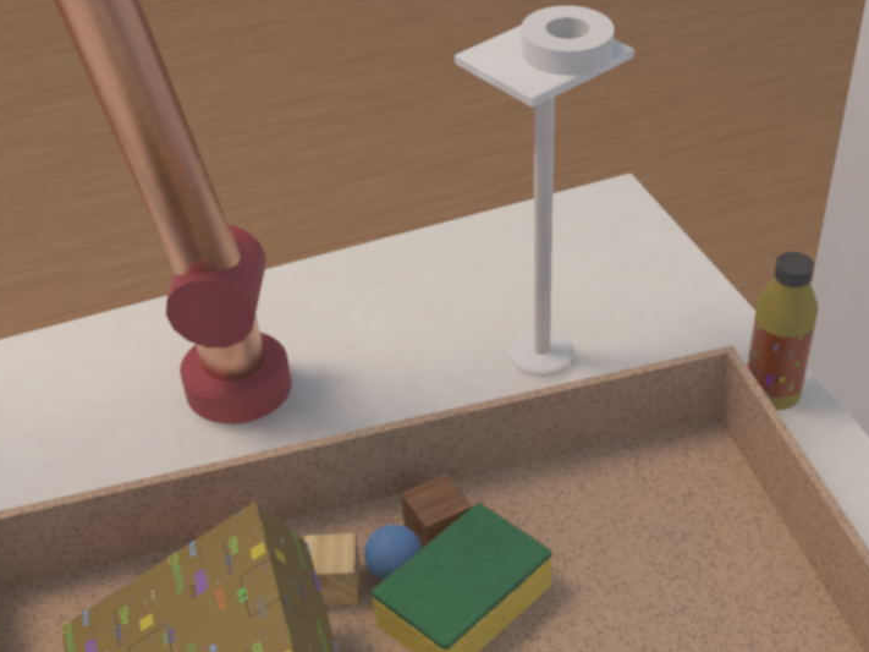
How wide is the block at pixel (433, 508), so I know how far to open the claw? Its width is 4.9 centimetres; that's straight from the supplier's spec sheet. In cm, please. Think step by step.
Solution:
Real span = 4.9 cm (as stated)
So the width is 4.9 cm.
